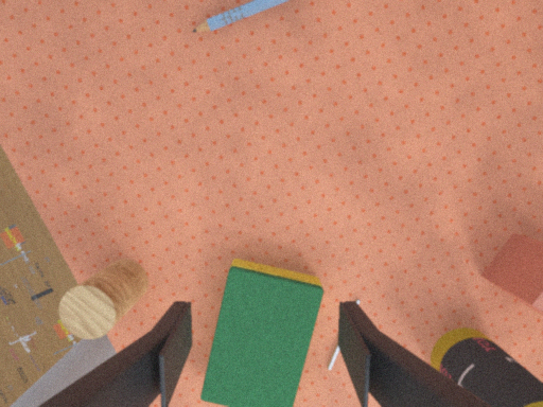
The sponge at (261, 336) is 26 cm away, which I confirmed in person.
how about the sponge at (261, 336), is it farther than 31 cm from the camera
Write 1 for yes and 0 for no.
0

